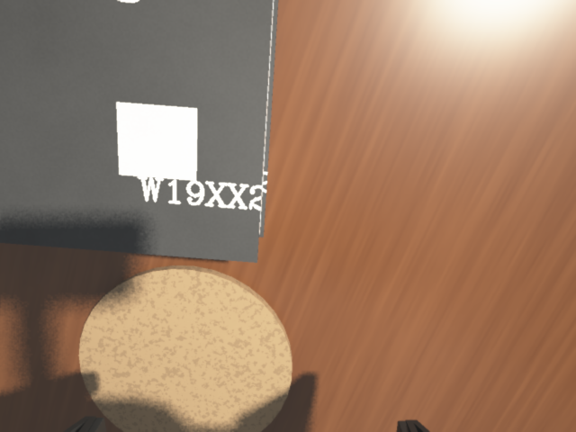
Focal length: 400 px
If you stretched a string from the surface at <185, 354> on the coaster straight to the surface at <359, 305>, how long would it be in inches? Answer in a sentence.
As the crow flies, the surface at <185, 354> on the coaster to the surface at <359, 305> is 3 inches.

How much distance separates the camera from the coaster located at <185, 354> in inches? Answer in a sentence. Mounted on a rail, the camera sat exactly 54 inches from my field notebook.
Along the camera's viewing axis, the coaster located at <185, 354> is 6.6 inches out.

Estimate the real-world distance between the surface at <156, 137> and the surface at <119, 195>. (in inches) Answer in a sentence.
The 3D distance between the surface at <156, 137> and the surface at <119, 195> comes to 0.9 inches.

